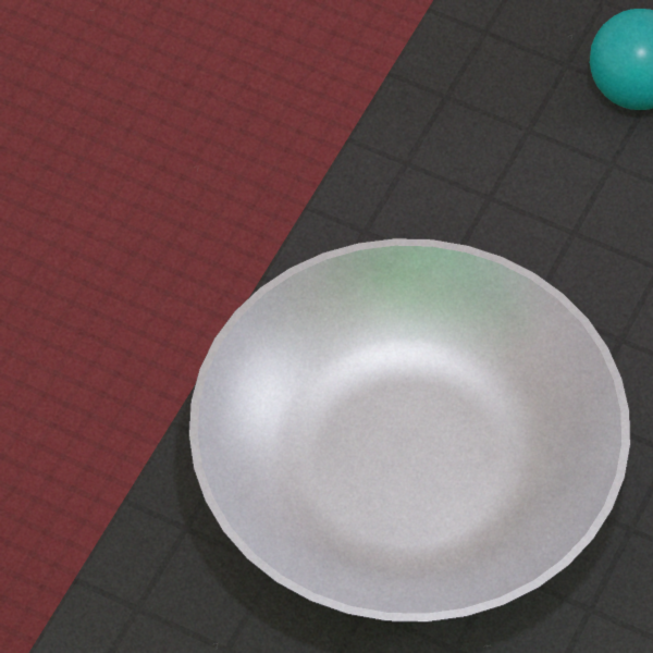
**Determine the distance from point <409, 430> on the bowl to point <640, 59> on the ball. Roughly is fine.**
18 cm

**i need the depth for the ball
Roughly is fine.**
114 cm

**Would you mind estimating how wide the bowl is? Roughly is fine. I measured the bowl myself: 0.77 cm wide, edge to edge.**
About 16 cm, going by the photo. Is 0.77 cm a typo?

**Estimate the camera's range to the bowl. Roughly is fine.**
109 cm

